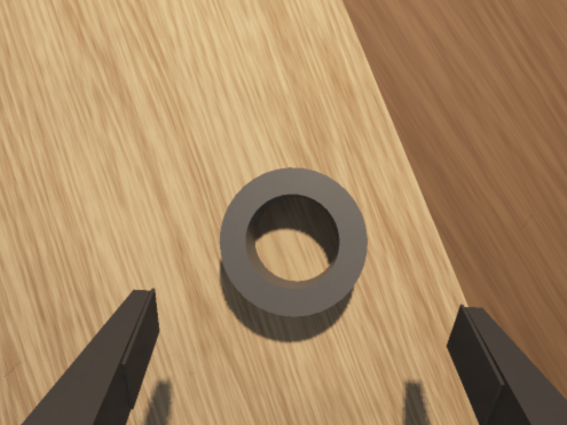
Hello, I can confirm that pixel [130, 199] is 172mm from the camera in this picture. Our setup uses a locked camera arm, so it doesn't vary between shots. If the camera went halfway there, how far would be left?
86mm.
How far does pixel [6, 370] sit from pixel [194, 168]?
114mm.
